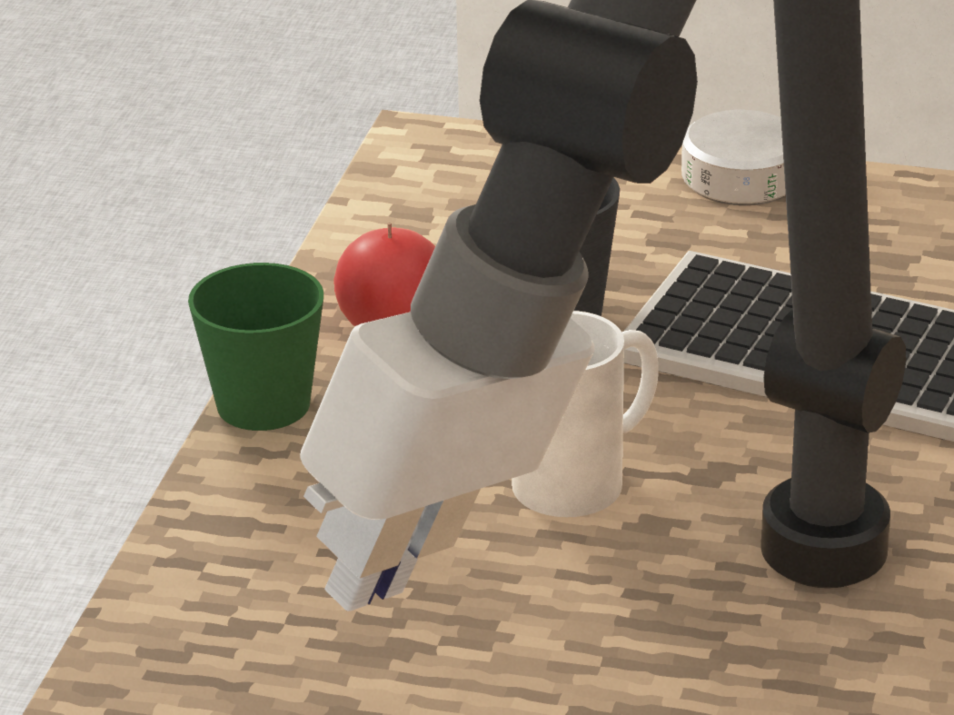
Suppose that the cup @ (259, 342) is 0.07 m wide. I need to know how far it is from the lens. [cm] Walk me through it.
True size ≈ 7.0 cm (as stated)
Opposite edges: (204, 361), (319, 329)
Size in the image = sqrt((319 - 204)^2 + (361 - 329)^2) = 119 px
Focal length ≈ 2840 px
Depth = focal length * true size / size in the image = 2840 * 7.0 / 119 = 167.1 cm
